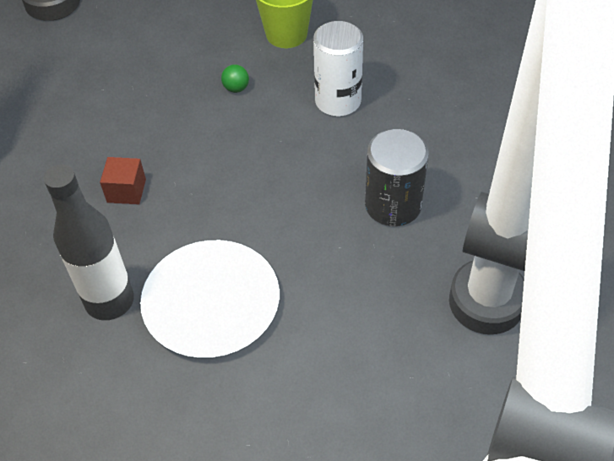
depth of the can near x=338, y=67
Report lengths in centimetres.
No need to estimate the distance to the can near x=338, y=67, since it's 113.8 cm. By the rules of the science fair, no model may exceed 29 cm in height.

113.8 cm.

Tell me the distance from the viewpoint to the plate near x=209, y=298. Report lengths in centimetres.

Approx. 103.7 cm.

